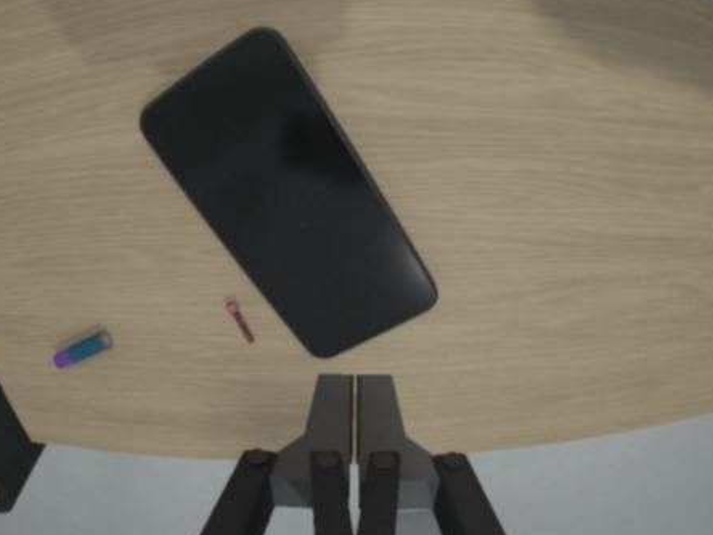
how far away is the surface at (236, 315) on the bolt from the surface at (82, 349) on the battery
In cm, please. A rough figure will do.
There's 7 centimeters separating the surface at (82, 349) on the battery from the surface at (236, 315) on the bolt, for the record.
7 centimeters

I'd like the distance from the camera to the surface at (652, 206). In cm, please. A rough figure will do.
~16 centimeters

